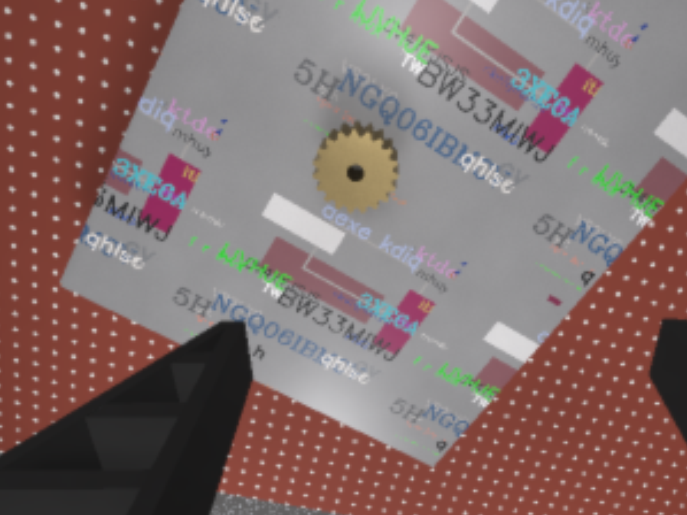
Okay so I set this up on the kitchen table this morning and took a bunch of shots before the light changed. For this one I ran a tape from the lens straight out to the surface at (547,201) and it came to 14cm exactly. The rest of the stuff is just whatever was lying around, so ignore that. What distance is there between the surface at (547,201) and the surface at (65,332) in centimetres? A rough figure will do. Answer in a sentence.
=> The 3D distance between the surface at (547,201) and the surface at (65,332) comes to 16cm.
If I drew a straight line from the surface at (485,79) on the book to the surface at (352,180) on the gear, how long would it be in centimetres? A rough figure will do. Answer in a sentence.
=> In the real scene, the surface at (485,79) on the book and the surface at (352,180) on the gear are separated by 4cm, point to point.
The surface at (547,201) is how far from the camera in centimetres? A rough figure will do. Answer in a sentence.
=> Relative to the camera, the surface at (547,201) sits at a depth of 14cm.
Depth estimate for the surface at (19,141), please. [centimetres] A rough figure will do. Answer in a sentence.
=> In camera coordinates, the surface at (19,141) has a depth of 17cm.
